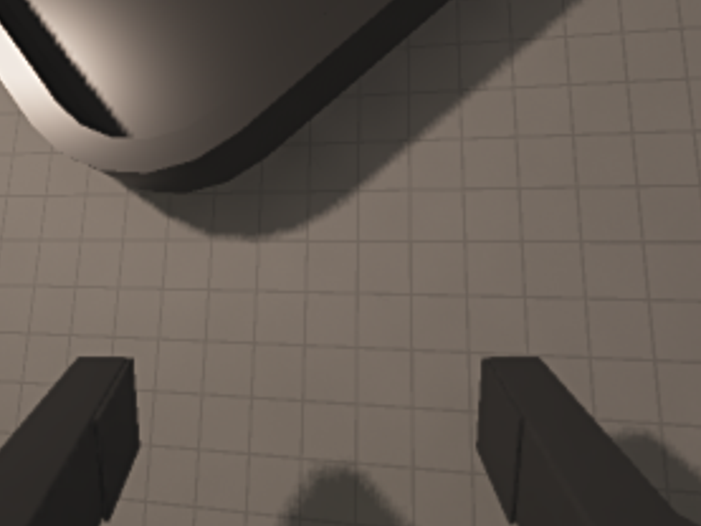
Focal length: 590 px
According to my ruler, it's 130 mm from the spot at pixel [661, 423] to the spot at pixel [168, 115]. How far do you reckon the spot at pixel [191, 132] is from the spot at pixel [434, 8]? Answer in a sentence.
I get 67 mm.
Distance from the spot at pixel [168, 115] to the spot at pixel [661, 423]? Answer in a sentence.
It comes to 130 mm.
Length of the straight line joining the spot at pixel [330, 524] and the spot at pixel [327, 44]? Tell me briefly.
104 mm
